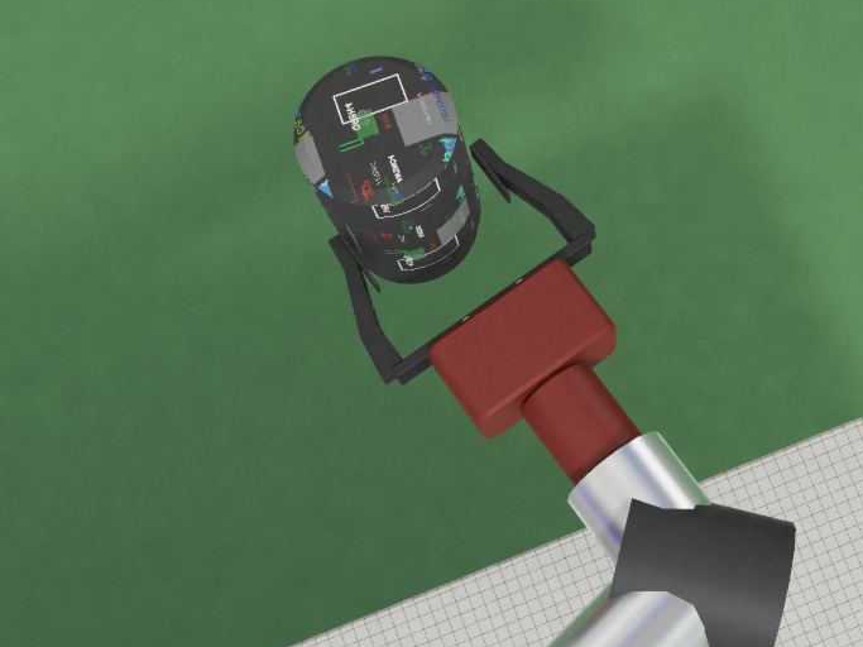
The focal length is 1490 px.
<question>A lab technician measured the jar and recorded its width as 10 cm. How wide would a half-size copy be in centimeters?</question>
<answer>5</answer>
